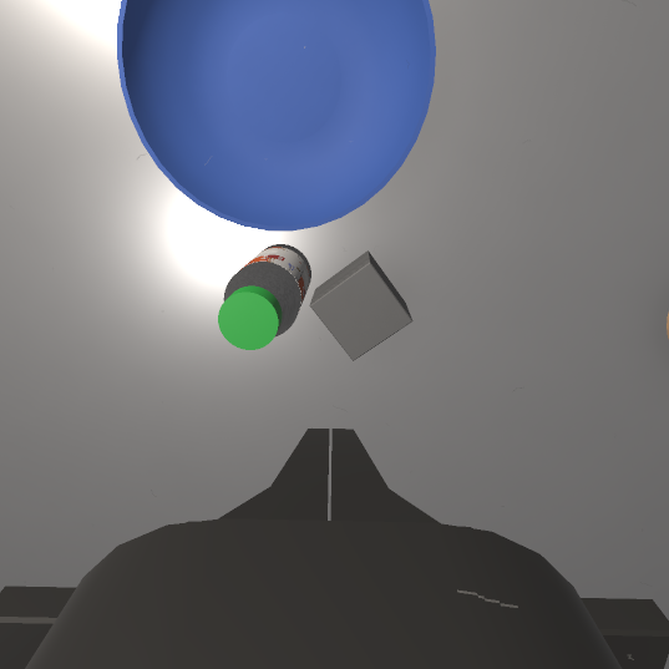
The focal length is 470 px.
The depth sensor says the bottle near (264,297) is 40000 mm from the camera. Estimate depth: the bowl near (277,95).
approx. 302 mm
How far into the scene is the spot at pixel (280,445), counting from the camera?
approx. 389 mm
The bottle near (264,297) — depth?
That 40000 mm doesn't fit this picture. I'd estimate 230 mm.
